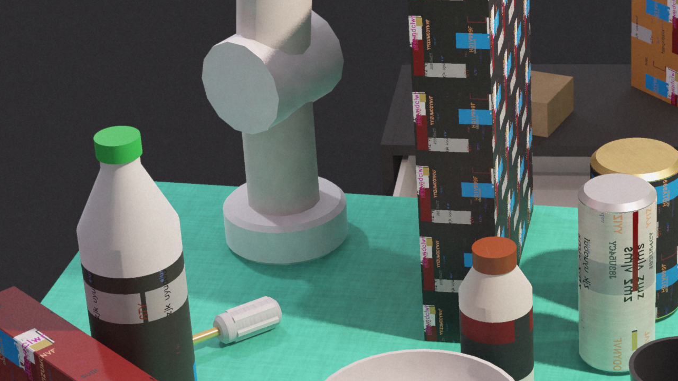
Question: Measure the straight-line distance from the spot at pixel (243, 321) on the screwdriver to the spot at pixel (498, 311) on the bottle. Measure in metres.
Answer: 0.21

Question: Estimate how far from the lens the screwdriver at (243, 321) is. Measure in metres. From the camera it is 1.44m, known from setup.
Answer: 1.44

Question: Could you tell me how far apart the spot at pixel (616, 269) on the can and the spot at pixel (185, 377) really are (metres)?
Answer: 0.3

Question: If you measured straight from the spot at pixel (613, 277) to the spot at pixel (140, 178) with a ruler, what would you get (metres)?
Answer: 0.33

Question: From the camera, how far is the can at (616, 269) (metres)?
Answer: 1.34

